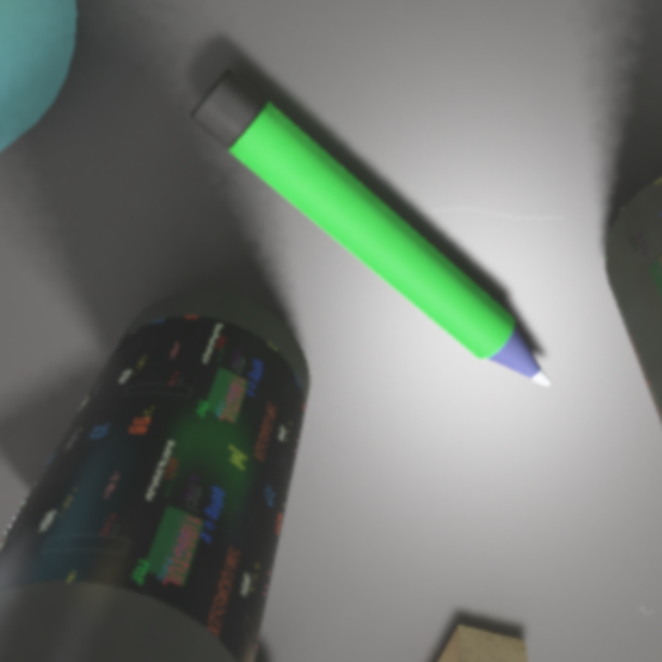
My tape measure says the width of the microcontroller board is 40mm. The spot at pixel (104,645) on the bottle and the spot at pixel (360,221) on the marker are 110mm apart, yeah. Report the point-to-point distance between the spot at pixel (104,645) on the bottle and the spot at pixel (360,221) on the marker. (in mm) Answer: 110
